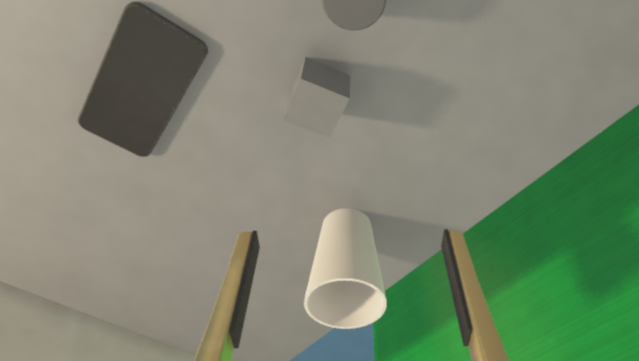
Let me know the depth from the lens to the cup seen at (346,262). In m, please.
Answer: 0.44 metres
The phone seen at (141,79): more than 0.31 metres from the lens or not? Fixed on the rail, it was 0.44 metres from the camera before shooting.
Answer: yes
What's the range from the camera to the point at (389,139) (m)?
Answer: 0.47 metres
